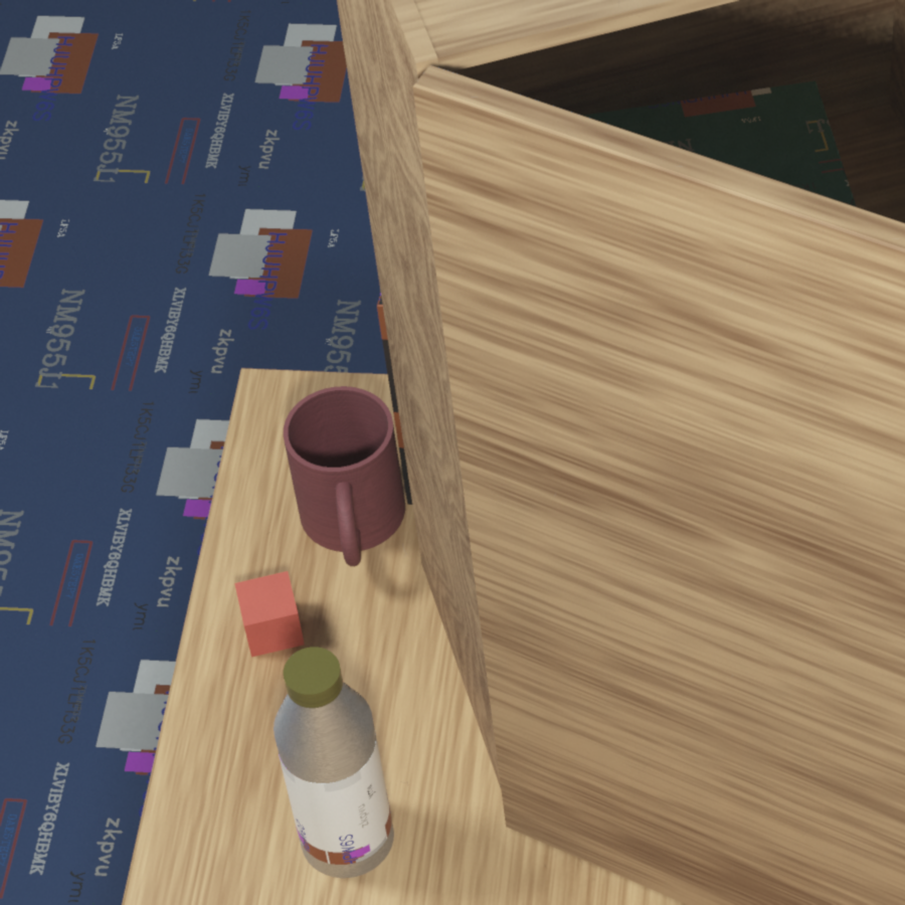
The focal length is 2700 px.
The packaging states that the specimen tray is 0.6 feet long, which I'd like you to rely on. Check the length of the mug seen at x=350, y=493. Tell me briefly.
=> Estimated 0.3 feet.
